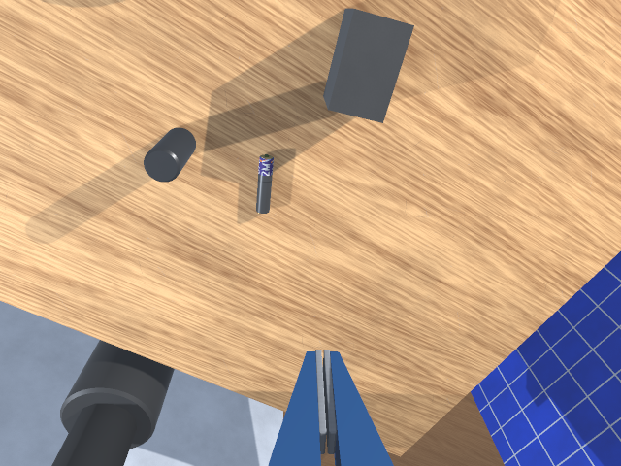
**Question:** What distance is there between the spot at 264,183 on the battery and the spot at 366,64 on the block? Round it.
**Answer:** About 0.11 m

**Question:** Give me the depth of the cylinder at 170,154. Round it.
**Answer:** About 0.26 m

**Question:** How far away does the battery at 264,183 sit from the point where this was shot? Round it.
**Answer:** About 0.32 m

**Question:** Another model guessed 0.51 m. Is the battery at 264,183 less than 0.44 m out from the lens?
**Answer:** Yes

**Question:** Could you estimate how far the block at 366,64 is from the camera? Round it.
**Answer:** About 0.25 m

